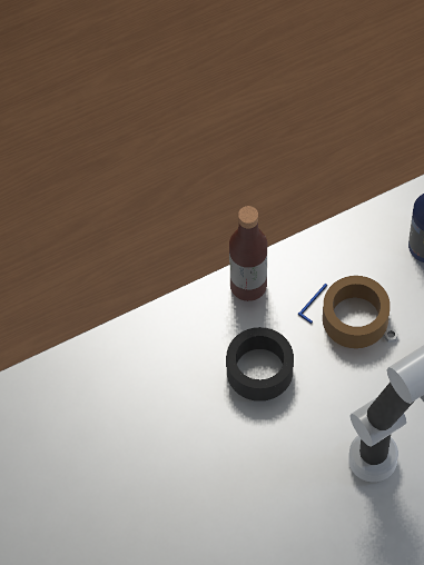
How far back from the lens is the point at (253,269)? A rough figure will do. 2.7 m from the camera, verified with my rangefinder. 2.7 m.
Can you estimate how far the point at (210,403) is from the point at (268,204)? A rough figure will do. 1 m.
